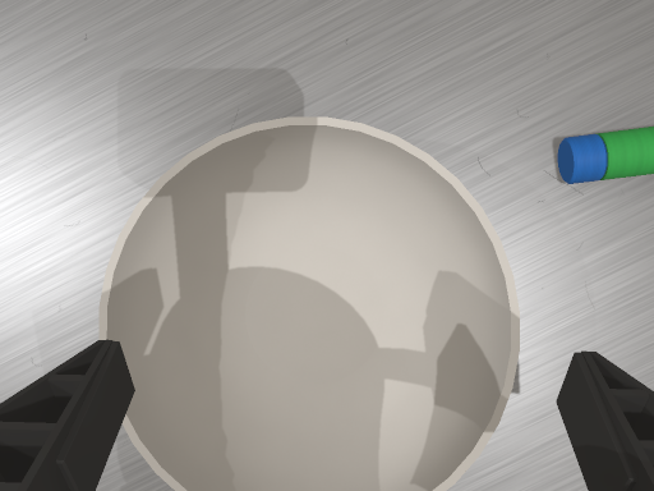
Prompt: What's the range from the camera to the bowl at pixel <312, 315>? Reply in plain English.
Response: 23.5 centimetres or so.

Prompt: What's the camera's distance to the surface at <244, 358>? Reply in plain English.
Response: Estimated at 23.6 centimetres.

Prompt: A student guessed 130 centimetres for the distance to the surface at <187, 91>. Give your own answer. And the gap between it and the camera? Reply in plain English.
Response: It's roughly 24.3 centimetres from the lens.

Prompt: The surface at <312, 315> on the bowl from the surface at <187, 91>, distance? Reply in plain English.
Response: Looks like 11.2 centimetres.

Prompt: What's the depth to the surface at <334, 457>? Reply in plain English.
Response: 22.2 centimetres.

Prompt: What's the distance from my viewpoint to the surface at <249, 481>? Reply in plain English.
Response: About 21.3 centimetres from the camera.

